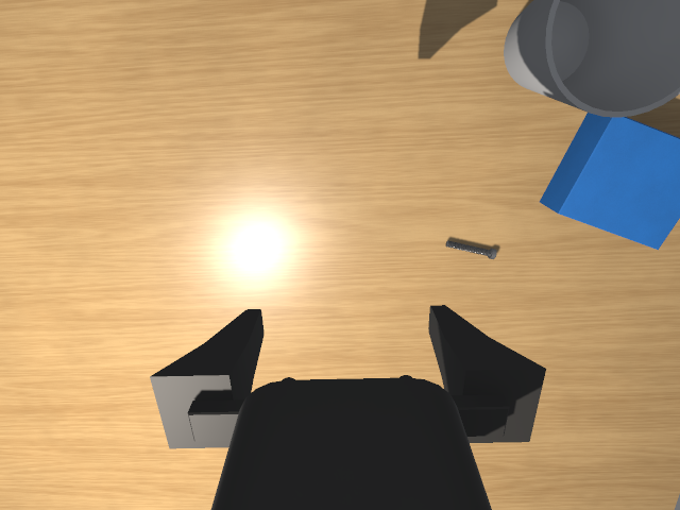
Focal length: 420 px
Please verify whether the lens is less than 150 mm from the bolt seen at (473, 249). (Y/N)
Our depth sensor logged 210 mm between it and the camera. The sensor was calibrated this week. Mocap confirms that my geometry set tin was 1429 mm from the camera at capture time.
N
